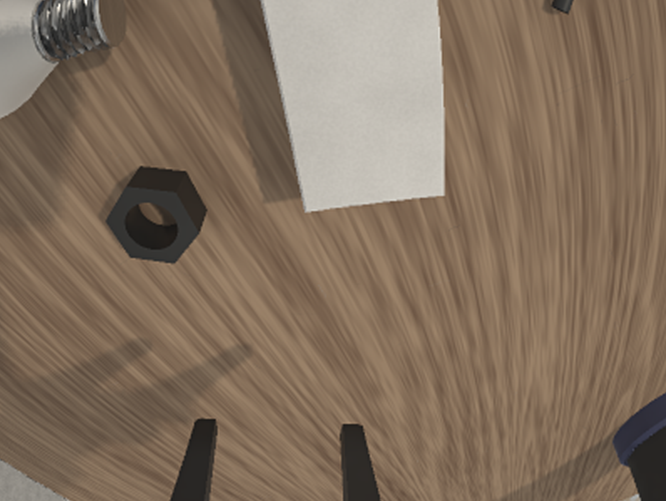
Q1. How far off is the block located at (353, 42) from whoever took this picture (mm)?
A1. 87 millimetres.

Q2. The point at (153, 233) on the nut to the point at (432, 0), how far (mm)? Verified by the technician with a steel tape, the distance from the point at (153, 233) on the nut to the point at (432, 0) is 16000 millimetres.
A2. About 104 millimetres, going by the photo. Is 16000 millimetres a typo?

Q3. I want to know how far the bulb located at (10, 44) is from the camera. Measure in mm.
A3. 68 millimetres.

